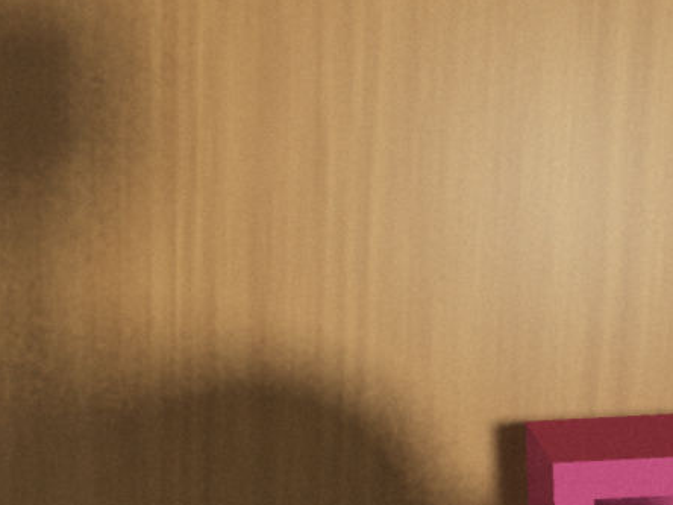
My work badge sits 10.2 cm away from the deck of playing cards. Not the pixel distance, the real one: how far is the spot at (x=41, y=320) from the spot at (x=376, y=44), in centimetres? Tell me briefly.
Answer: The Euclidean distance from the spot at (x=41, y=320) to the spot at (x=376, y=44) measures 7.2 cm.
